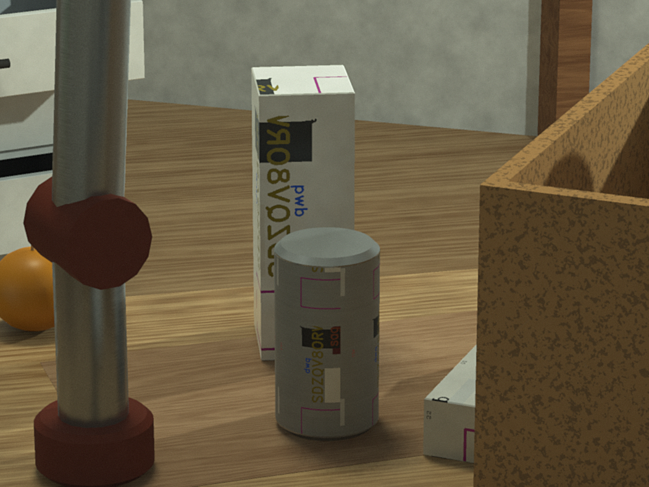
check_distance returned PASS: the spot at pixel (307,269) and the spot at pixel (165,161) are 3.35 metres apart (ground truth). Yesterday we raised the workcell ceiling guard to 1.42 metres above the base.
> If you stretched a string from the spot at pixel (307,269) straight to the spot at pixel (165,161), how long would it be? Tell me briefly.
I get 3.35 metres.
